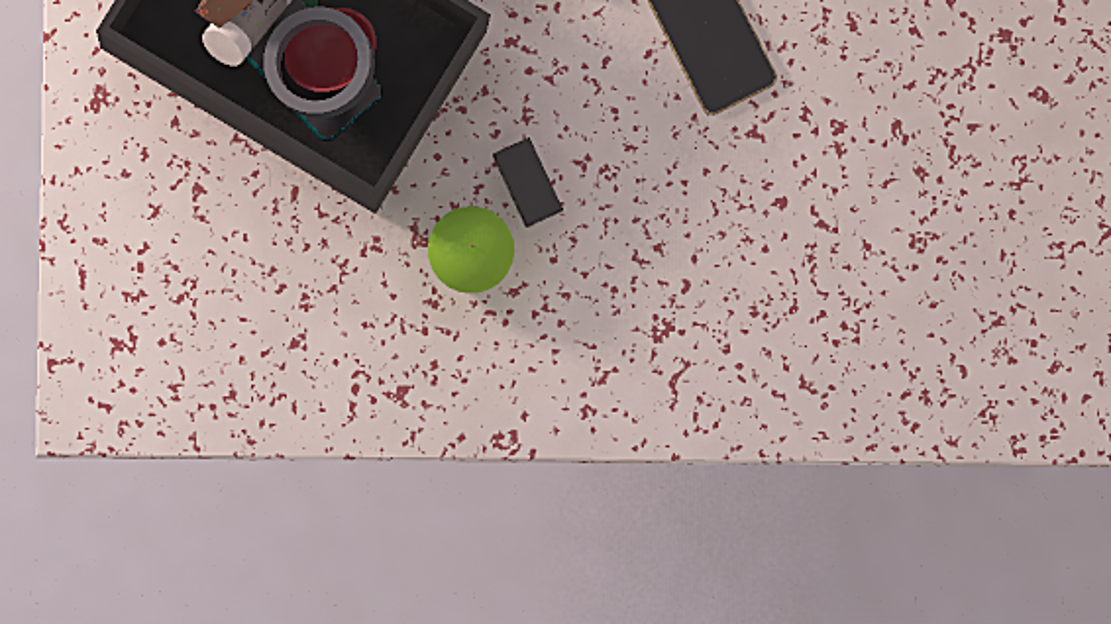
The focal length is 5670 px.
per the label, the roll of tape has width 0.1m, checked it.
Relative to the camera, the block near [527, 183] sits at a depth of 5.11m.
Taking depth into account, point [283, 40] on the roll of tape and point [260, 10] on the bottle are 0.03m apart.
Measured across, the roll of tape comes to 0.1m.
